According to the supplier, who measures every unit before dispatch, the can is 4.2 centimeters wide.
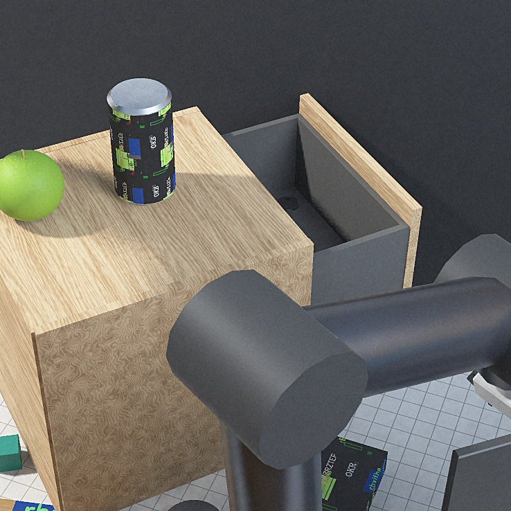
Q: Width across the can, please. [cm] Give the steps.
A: Real span = 4.2 cm (as stated)
No estimate is needed, so the answer is 4.2 cm.
